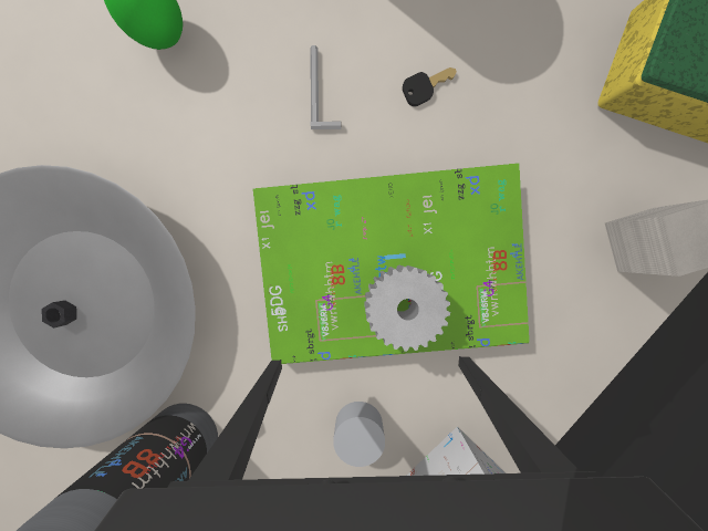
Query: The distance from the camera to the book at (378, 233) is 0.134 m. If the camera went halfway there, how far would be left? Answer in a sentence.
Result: Going by the figure you gave, it's 0.067 m.
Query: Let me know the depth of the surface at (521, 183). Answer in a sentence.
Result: The depth is 0.144 m.
